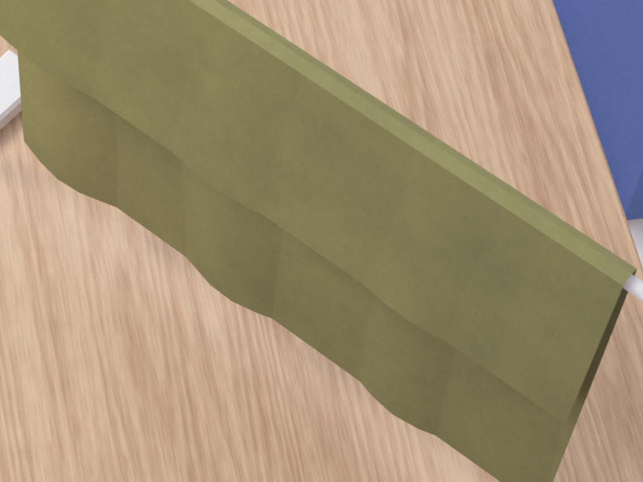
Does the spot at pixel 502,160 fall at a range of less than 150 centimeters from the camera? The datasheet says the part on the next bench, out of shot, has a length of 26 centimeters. yes
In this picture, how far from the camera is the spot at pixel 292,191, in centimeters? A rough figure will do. approximately 99 centimeters
